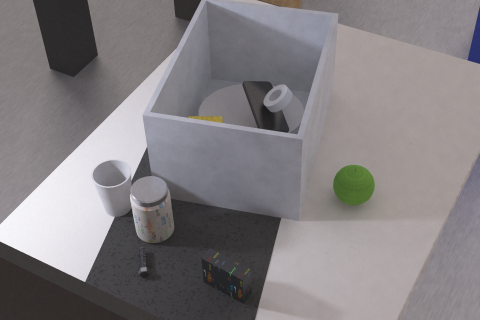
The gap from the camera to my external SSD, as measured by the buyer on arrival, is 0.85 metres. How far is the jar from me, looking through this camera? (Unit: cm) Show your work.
Actual size ≈ 13.0 cm
Endpoints: (146, 176), (157, 242)
Apparent size = √((157 - 146)² + (242 - 176)²) = 67 px
Focal length ≈ 770 px
Depth = focal length × actual size / apparent size = 770 × 13.0 / 67 = 149.4 cm
